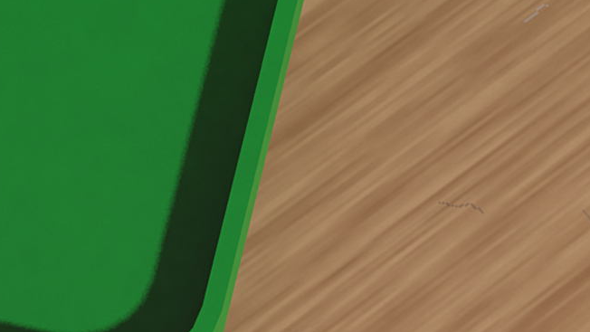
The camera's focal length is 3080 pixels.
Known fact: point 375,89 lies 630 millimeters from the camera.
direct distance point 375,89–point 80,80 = 60 millimeters.
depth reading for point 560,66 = 633 millimeters.
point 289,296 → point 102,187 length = 44 millimeters.
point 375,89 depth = 630 millimeters.
